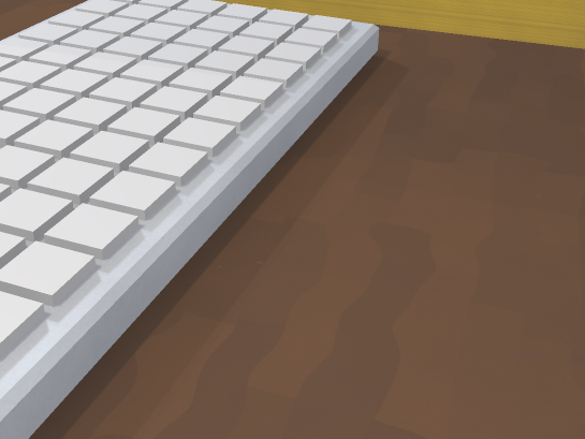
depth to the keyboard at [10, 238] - 0.196 m
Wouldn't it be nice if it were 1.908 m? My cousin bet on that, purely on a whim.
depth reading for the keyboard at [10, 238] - 0.196 m
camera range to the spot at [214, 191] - 0.225 m
